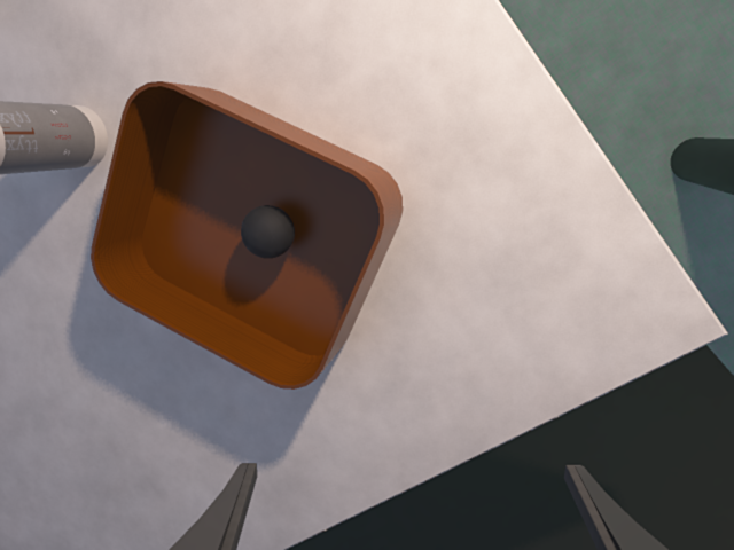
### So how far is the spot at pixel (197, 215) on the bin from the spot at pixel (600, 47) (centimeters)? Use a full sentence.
In the real scene, the spot at pixel (197, 215) on the bin and the spot at pixel (600, 47) are separated by 99.3cm, point to point.

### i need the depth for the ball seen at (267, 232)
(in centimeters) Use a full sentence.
The ball seen at (267, 232) has a depth from the camera of 40.7cm.

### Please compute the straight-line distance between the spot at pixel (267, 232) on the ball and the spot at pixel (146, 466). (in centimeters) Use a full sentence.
The distance from the spot at pixel (267, 232) on the ball to the spot at pixel (146, 466) is 32.4cm.

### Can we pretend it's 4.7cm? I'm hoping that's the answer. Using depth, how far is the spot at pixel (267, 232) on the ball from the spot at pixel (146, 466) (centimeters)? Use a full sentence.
A straight line from the spot at pixel (267, 232) on the ball to the spot at pixel (146, 466) would be 32.4cm long.

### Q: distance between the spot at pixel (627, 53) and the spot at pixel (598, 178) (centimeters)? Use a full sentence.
Taking depth into account, the spot at pixel (627, 53) and the spot at pixel (598, 178) are 89.7cm apart.

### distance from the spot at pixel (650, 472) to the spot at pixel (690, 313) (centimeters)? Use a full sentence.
In the real scene, the spot at pixel (650, 472) and the spot at pixel (690, 313) are separated by 38.7cm, point to point.

